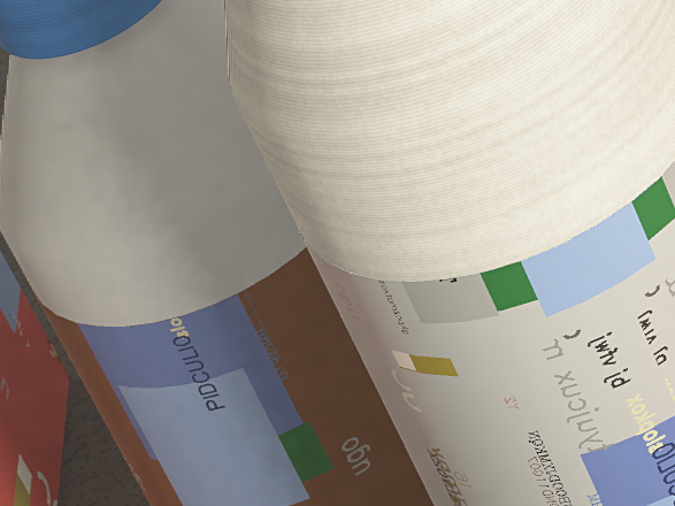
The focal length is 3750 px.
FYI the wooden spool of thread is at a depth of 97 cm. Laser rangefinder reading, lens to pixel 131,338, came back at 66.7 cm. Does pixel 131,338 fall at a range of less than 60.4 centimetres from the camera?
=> nope
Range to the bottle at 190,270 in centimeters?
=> 65.6 centimetres
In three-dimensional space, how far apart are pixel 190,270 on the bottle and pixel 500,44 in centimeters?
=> 12.7 centimetres
